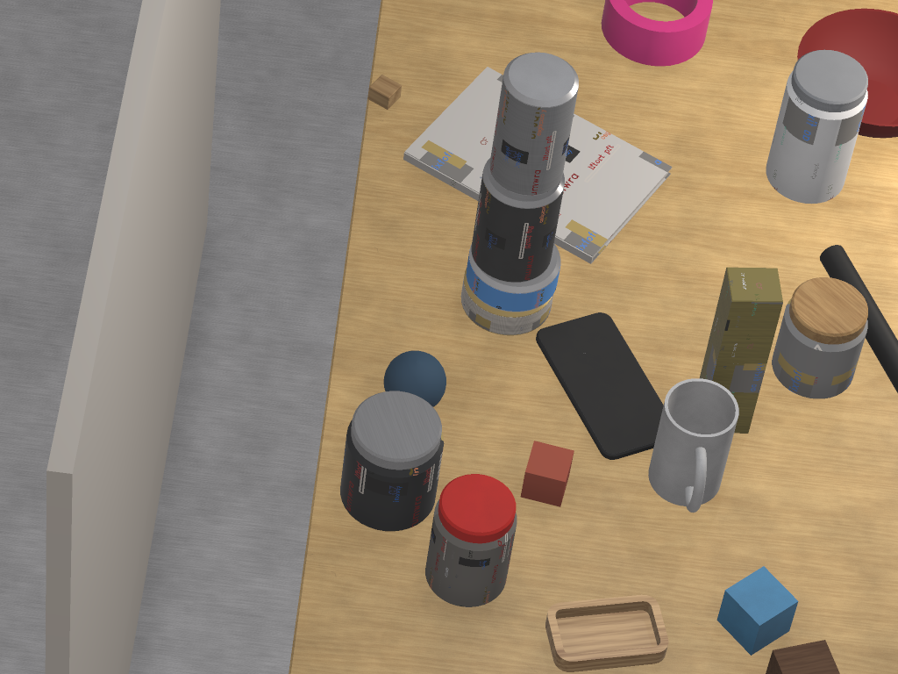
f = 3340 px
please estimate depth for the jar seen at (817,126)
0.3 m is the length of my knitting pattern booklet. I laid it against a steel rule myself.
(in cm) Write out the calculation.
Actual span ≈ 15.5 cm
Endpoints: (799, 202), (836, 51)
Span in the image = √((836 − 799)² + (202 − 51)²) = 155 px
Depth = focal length × actual span ÷ span in the image = 3340 × 15.5 ÷ 155 = 334.0 cm
